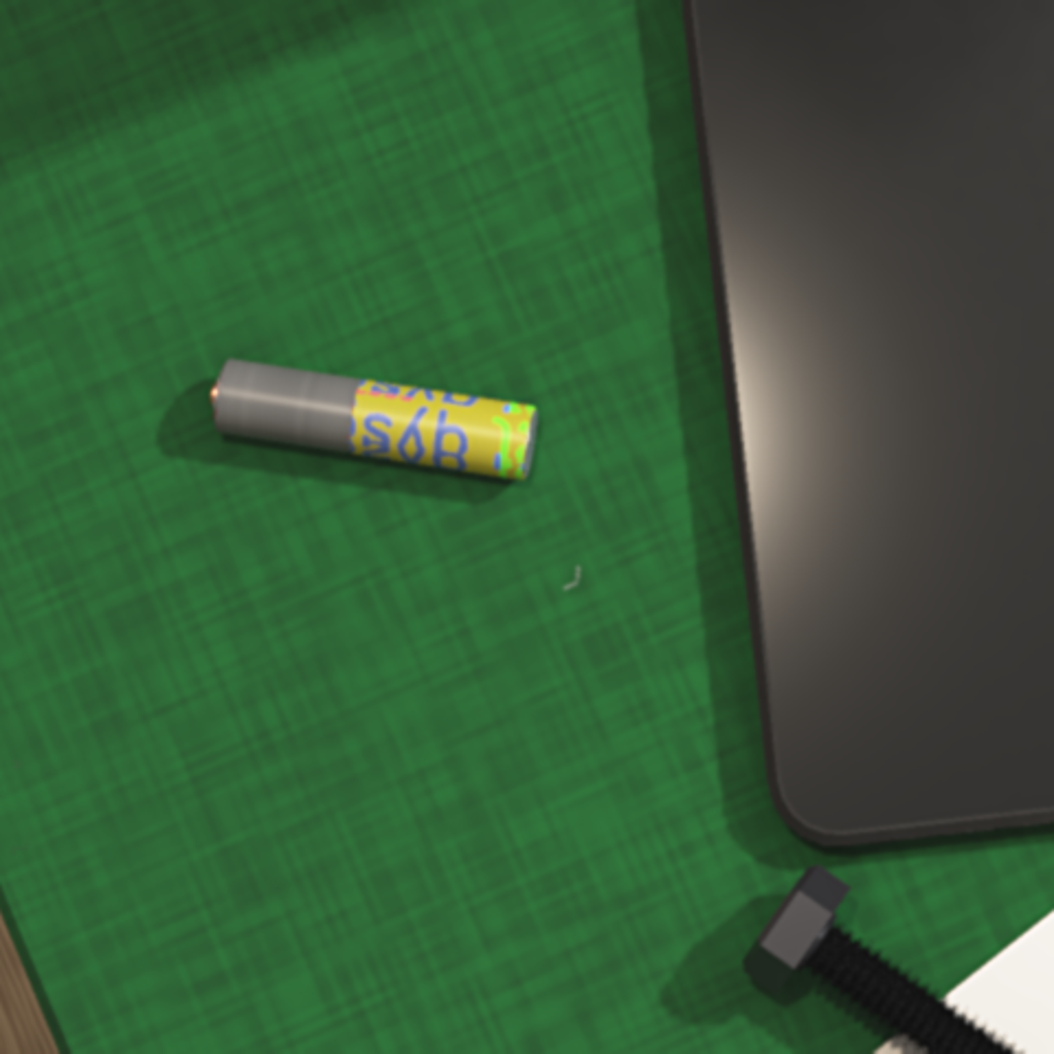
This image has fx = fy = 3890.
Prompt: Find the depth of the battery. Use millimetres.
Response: 541 millimeters

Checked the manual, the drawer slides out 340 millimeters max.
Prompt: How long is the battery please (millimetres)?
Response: 45 millimeters

